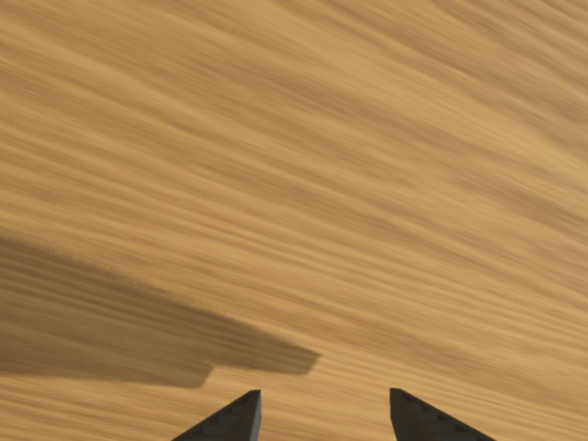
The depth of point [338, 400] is 15 centimetres.
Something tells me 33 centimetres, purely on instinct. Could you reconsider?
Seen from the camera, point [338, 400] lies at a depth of 15 centimetres.
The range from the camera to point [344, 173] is 12.1 centimetres.
